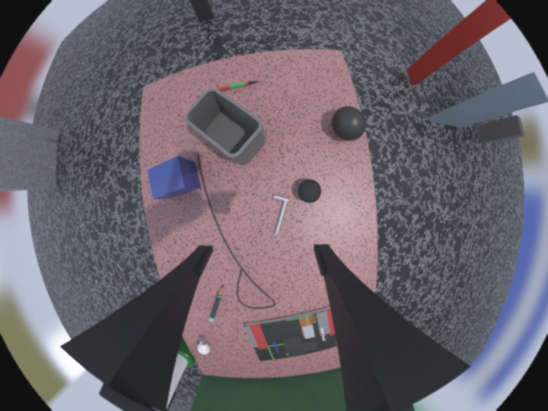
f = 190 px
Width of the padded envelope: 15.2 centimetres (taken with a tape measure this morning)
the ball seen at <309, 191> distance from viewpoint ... 30.9 centimetres
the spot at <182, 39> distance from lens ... 105.6 centimetres
